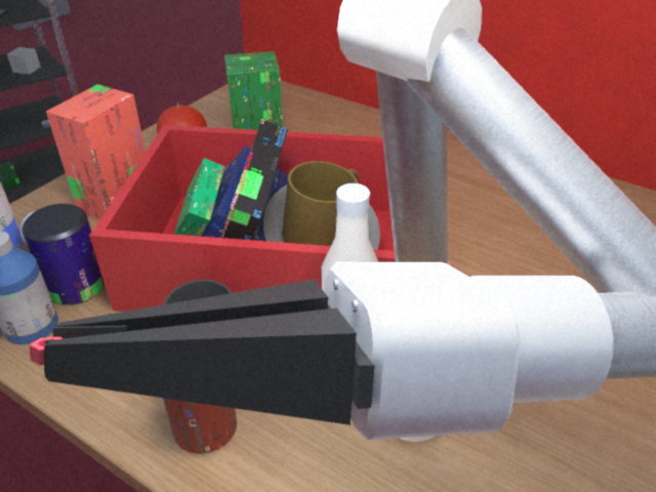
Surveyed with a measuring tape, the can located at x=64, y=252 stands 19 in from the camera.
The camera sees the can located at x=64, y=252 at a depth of 19 in.
